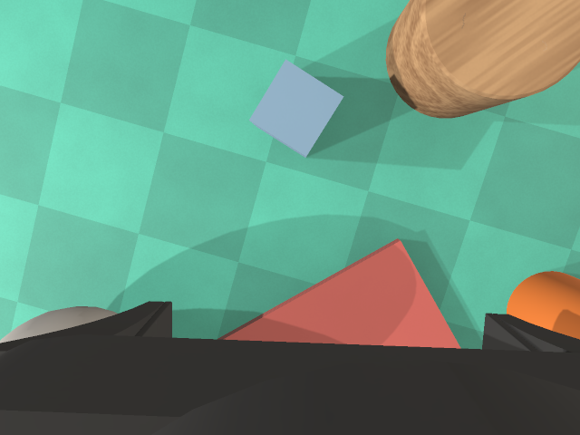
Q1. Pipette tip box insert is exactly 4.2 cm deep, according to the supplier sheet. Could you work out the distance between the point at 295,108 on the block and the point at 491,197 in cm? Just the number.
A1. 10.3

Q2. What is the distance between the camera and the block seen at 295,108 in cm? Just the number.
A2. 17.4

